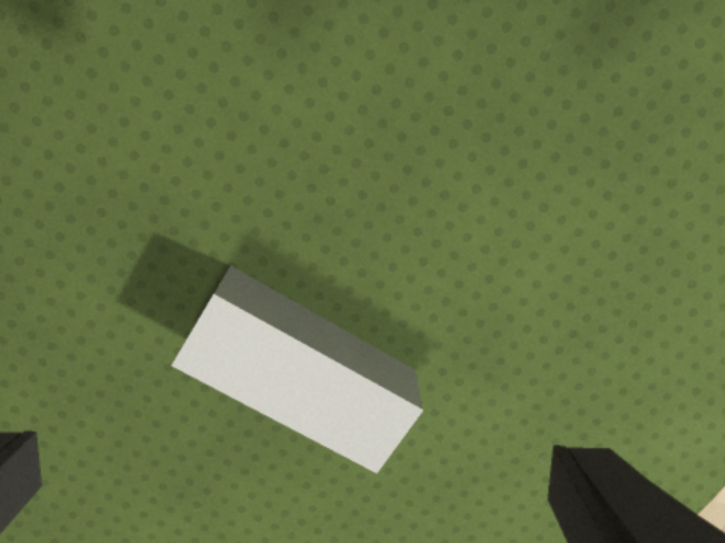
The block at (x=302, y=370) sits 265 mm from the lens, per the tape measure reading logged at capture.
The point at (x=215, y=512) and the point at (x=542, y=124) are 241 mm apart.
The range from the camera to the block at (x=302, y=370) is 265 mm.
